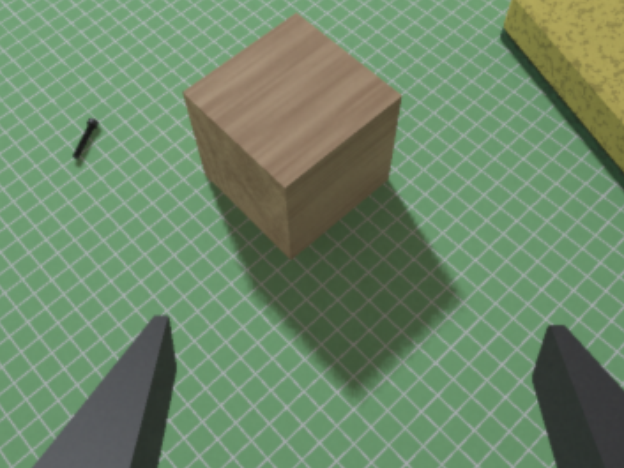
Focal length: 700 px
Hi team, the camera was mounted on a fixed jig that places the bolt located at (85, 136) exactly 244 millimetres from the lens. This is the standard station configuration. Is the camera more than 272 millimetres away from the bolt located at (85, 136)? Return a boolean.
False

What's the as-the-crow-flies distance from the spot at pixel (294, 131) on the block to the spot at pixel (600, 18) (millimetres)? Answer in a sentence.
The 3D distance between the spot at pixel (294, 131) on the block and the spot at pixel (600, 18) comes to 120 millimetres.

